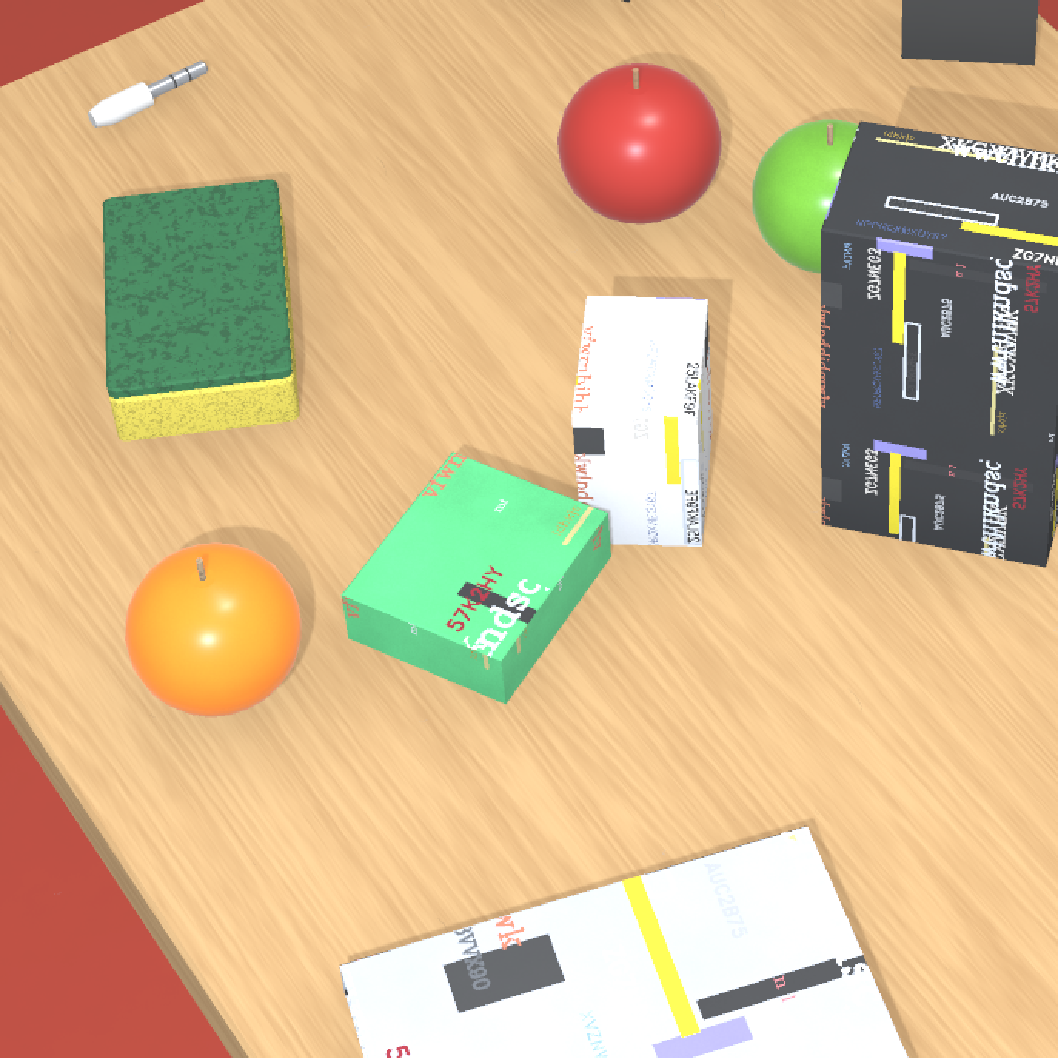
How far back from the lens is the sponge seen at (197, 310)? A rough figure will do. 136 centimetres or so.
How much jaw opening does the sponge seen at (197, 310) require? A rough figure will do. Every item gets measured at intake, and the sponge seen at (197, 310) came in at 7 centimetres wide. 7 centimetres wide.
